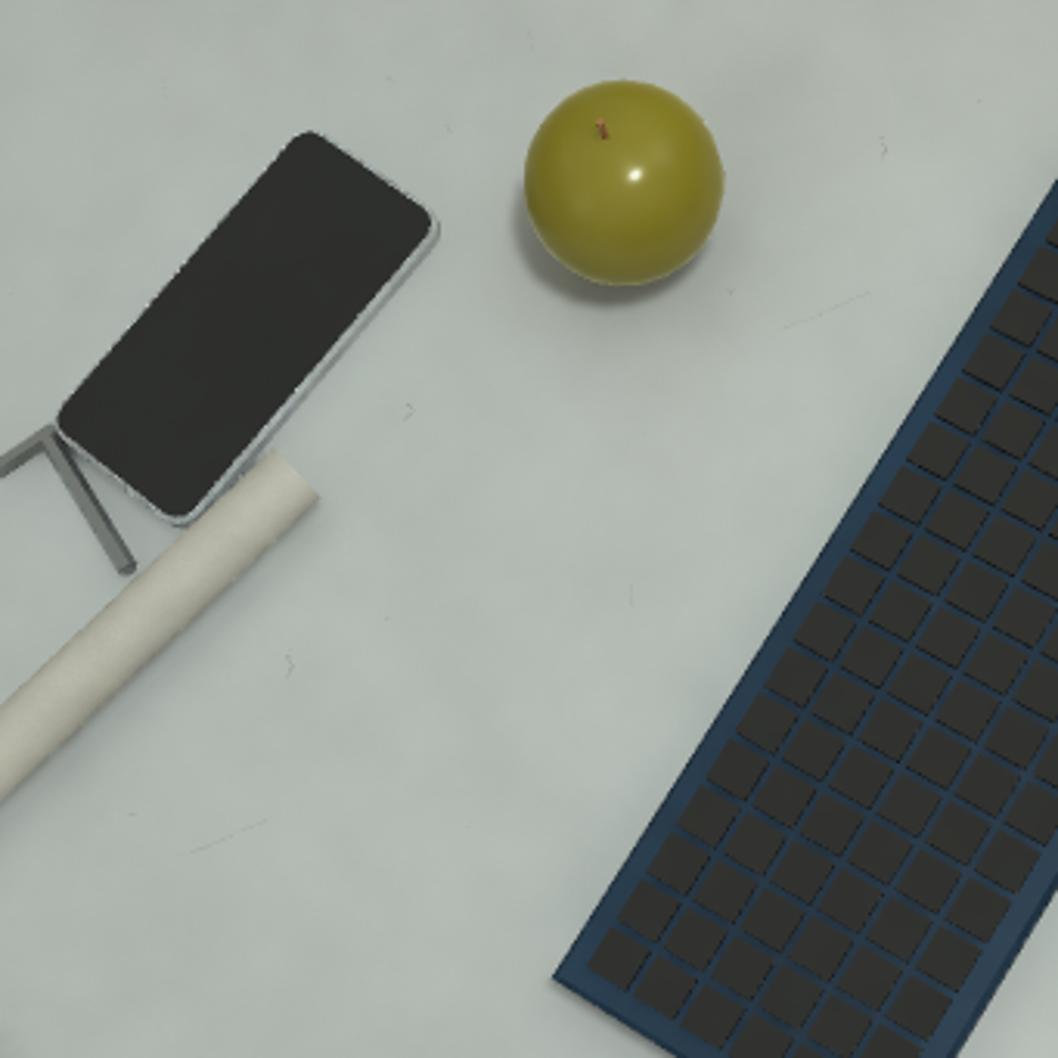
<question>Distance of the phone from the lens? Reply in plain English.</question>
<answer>The z-distance from the camera to the phone is 33.6 inches.</answer>
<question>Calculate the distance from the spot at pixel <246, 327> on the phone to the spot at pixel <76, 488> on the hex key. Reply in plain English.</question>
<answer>As the crow flies, the spot at pixel <246, 327> on the phone to the spot at pixel <76, 488> on the hex key is 3.5 inches.</answer>
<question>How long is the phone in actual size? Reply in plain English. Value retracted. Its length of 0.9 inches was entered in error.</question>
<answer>Along its longest axis, the phone measures 6 inches.</answer>
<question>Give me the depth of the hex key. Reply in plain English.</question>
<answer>The depth at the hex key is 33.5 inches.</answer>
